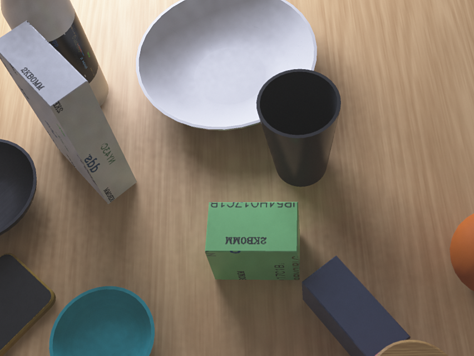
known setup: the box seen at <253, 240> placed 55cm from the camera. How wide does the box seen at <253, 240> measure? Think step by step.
Depth ≈ 55.0 cm (your figure)
Opposite edges: (206, 241), (299, 241)
Apparent span = 299 - 206 = 93 px
Focal length ≈ 670 px
True span = depth × apparent span / focal length = 55.0 × 93 / 670 = 7.6 cm
